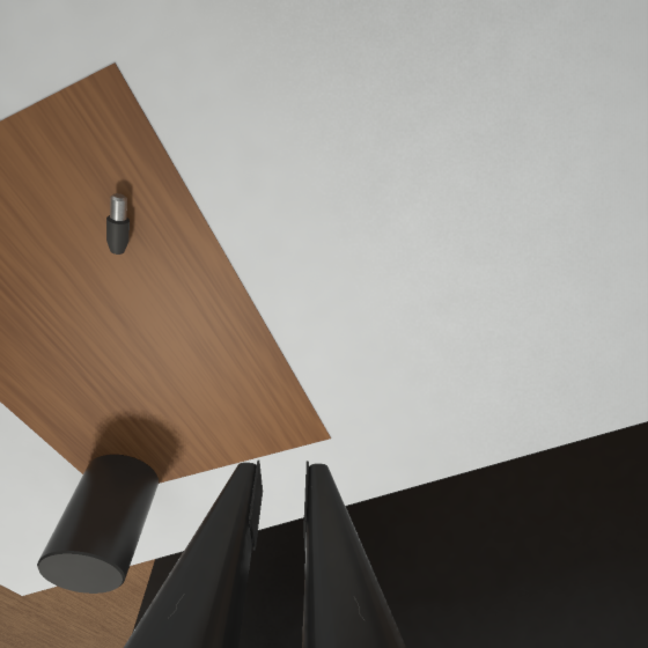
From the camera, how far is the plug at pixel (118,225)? It's 24.6 cm away.
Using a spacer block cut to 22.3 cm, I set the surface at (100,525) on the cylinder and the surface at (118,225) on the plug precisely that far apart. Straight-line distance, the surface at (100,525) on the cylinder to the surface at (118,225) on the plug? It's 22.3 cm, as stated.
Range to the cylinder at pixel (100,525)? 32.6 cm from the camera.
